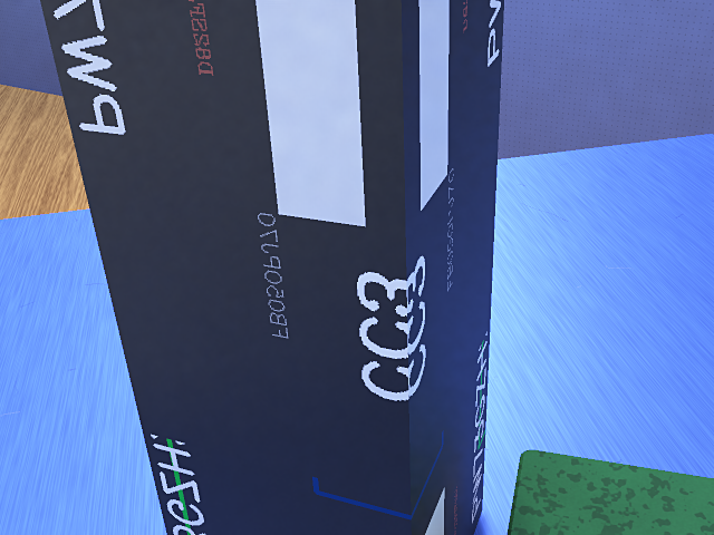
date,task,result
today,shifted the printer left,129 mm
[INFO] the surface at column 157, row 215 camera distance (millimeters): 158
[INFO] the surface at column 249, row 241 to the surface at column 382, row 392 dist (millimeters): 39
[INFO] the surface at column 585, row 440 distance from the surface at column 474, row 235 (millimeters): 133
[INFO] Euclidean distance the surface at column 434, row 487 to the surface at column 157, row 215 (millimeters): 90
